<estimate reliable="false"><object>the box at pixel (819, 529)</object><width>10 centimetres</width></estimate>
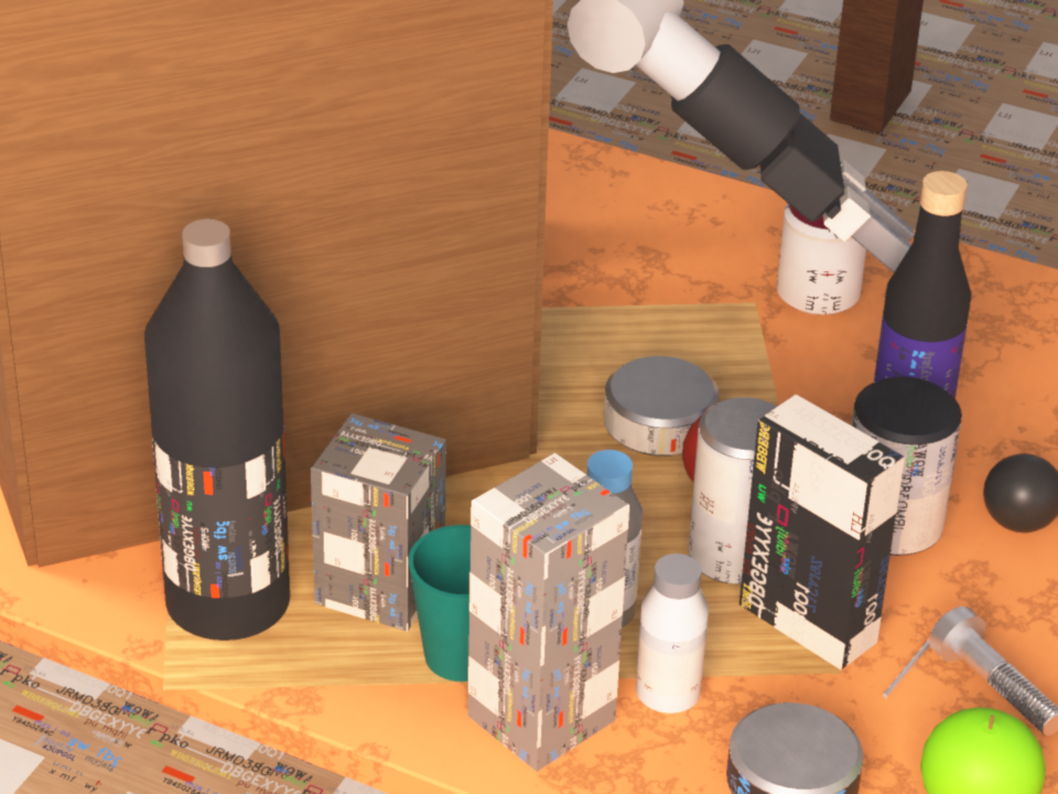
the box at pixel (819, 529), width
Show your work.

Distance from the camera: about 178.1 cm
Endpoints: (748, 522), (891, 543)
Span in pixels = sqrt((891 - 748)^2 + (543 - 522)^2) = 145 px
Focal length: about 2670 px
True span = distance from the camera * span in pixels / focal length = 178.1 * 145 / 2670 = 9.7 cm
